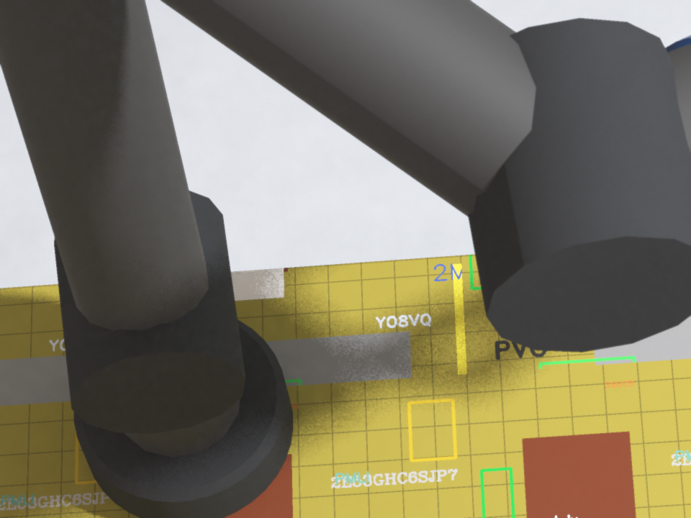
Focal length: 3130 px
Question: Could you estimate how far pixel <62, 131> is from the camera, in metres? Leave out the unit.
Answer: 1.167

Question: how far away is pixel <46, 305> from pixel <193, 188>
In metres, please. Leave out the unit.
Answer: 1.068

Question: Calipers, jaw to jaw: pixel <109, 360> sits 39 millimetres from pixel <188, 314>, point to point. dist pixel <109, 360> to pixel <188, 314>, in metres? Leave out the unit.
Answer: 0.039

